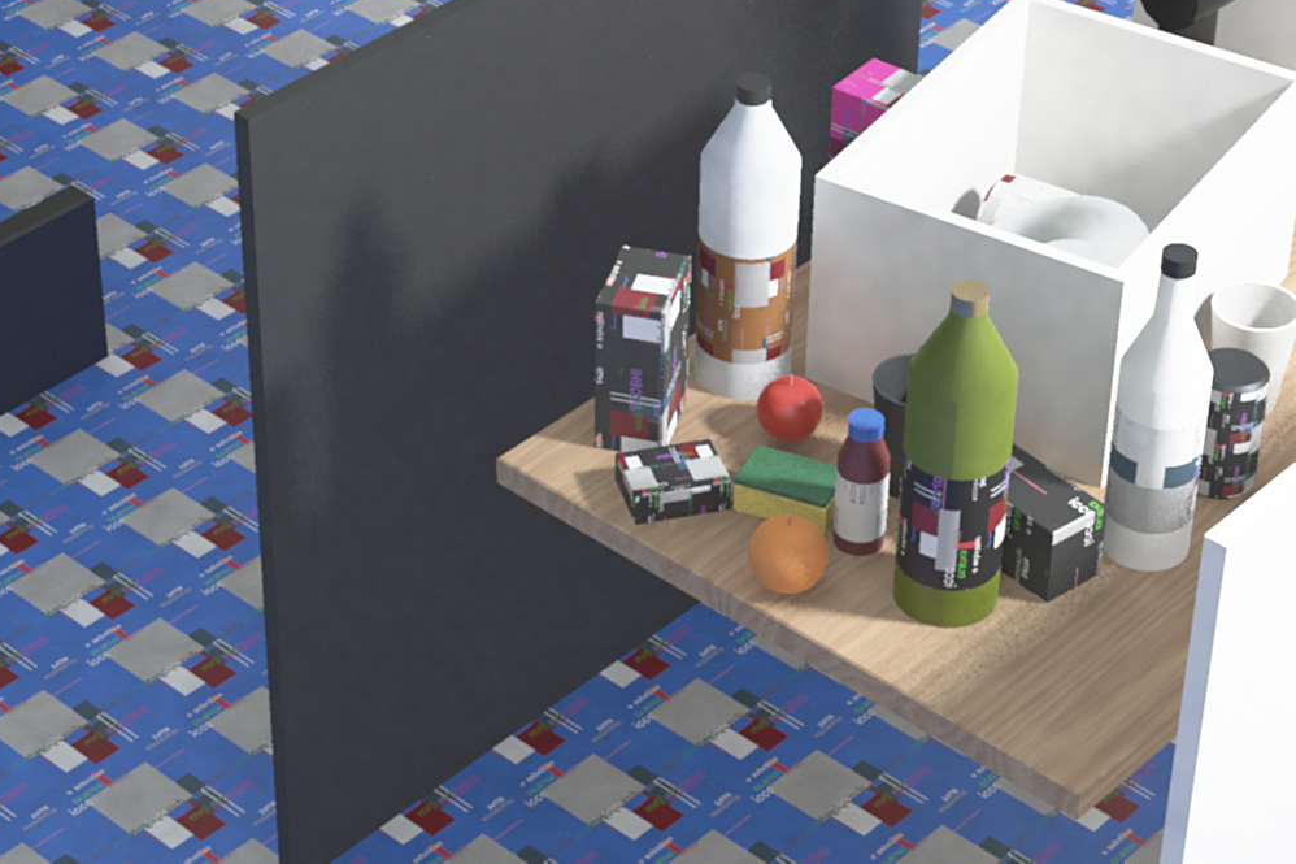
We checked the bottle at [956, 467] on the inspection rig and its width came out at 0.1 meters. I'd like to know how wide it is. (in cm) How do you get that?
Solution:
True size = 10.0 cm (your figure)
Answer: 10.0 cm
